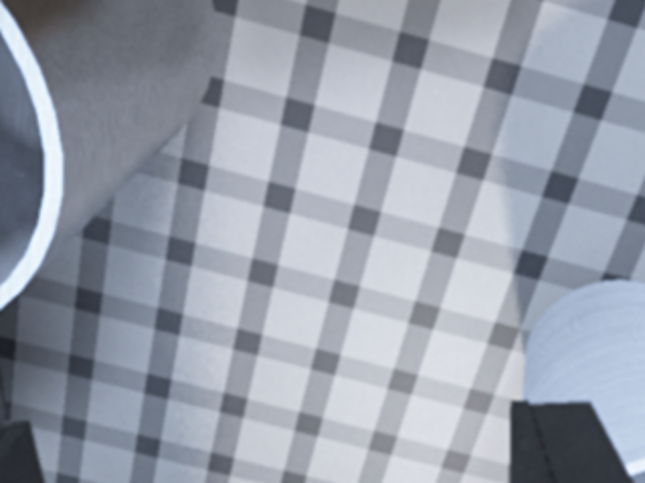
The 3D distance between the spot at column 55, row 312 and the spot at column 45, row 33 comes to 17.1 cm.
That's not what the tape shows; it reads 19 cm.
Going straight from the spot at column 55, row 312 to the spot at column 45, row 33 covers 19 cm.
